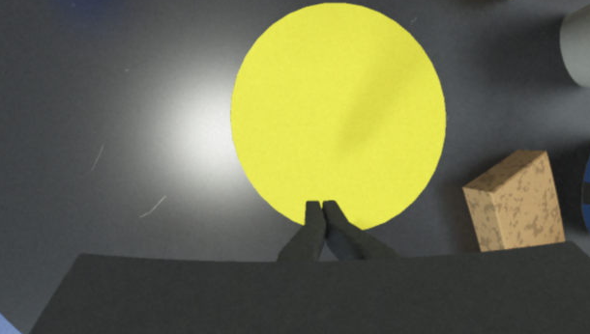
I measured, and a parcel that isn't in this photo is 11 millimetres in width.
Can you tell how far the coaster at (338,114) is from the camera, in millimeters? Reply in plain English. The scene depth at the coaster at (338,114) is 163 millimetres.
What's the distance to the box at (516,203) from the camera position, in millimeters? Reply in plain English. Seen from the camera, the box at (516,203) lies at a depth of 168 millimetres.
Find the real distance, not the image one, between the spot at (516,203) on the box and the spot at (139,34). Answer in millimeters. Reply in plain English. Measured in 3D, the distance from the spot at (516,203) on the box to the spot at (139,34) is 179 millimetres.
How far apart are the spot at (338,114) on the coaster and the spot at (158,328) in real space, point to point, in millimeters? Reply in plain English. Straight-line distance, the spot at (338,114) on the coaster to the spot at (158,328): 118 millimetres.
